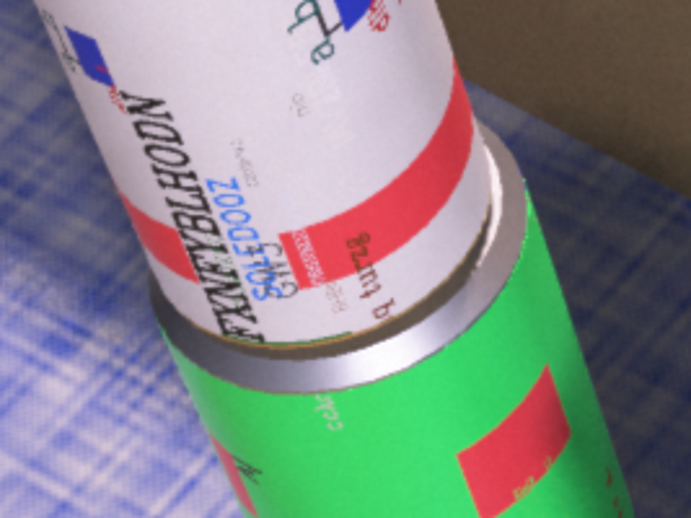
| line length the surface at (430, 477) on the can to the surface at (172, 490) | 0.126 meters |
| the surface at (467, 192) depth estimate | 0.74 meters |
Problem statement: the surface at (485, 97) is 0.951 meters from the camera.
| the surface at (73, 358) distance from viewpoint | 0.93 meters |
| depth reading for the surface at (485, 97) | 0.951 meters |
